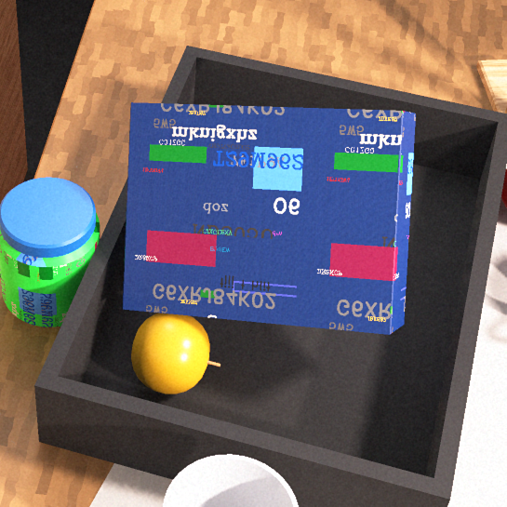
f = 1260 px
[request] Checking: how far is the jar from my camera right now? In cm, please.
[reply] 96.8
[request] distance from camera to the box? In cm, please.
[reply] 93.2
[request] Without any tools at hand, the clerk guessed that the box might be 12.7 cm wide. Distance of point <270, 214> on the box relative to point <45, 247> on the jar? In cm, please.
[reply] 17.4
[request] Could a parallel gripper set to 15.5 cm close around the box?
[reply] no
